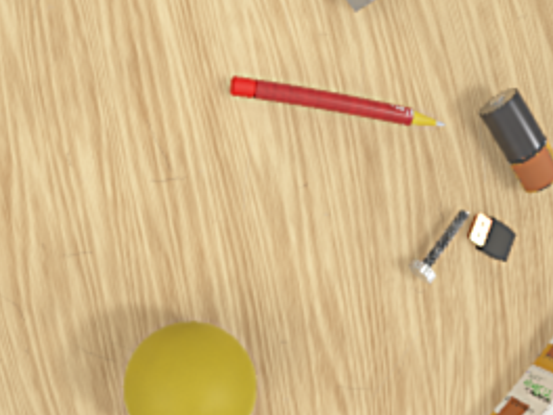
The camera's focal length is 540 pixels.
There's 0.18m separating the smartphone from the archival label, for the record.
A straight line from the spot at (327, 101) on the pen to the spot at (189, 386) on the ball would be 0.14m long.
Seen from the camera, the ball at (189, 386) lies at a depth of 0.19m.
